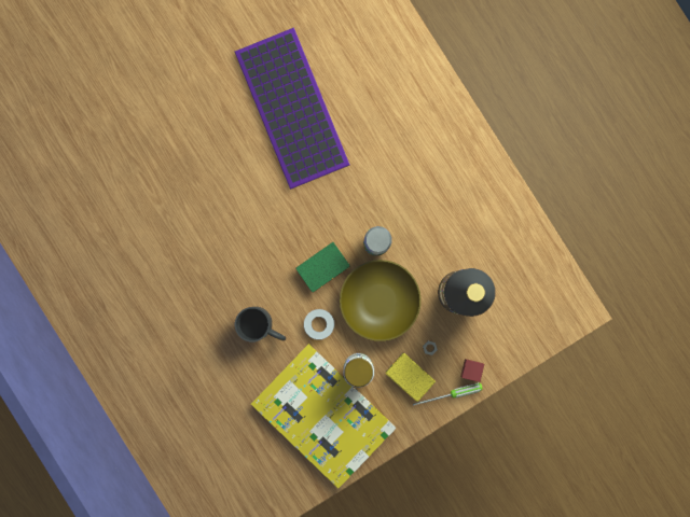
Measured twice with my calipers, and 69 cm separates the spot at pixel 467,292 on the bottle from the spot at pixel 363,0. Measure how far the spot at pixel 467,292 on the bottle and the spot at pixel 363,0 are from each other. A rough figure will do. 69 cm
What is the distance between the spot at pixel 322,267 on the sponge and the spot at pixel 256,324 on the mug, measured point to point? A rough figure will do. 18 cm
